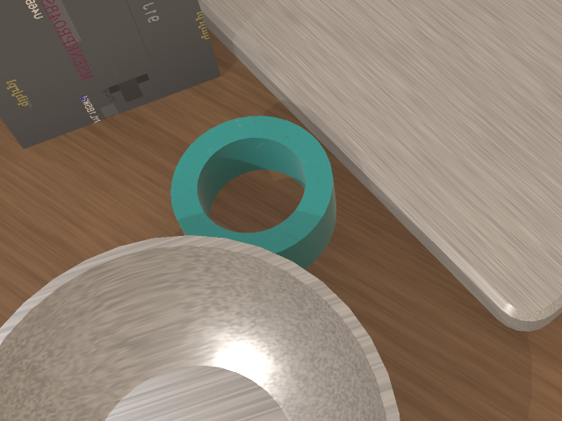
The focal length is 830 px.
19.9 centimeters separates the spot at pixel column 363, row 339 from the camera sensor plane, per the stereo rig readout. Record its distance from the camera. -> 19.9 centimeters
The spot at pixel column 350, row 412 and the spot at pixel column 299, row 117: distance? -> 10.1 centimeters
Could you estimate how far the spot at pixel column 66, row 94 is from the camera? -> 26.4 centimeters
